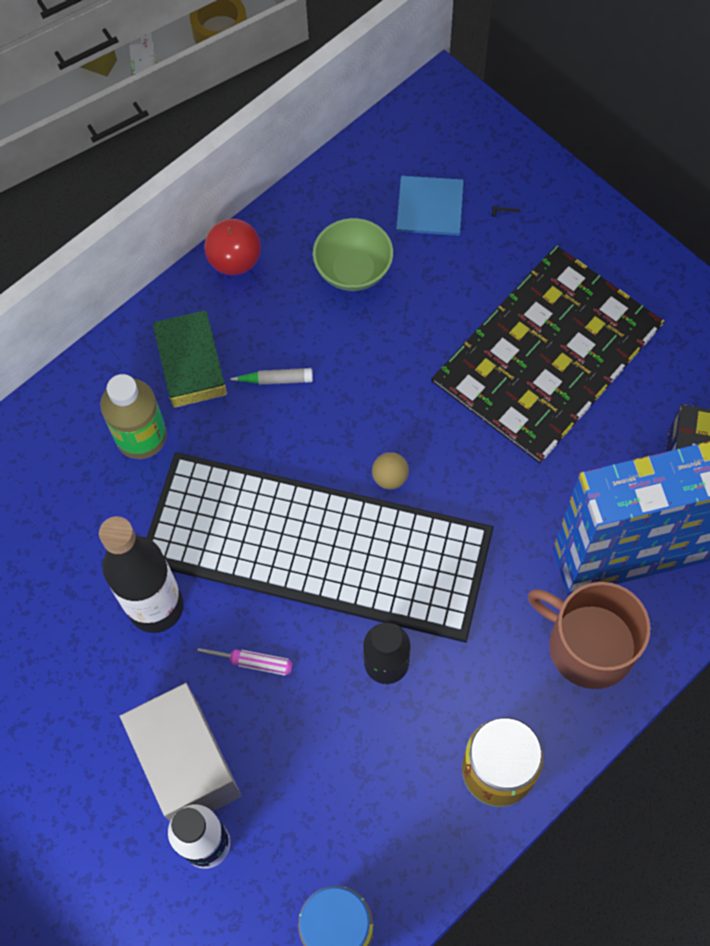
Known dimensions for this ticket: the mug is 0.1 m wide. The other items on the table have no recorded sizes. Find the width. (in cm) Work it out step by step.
Actual size: about 10.0 cm (from the question)
Answer: 10.0 cm
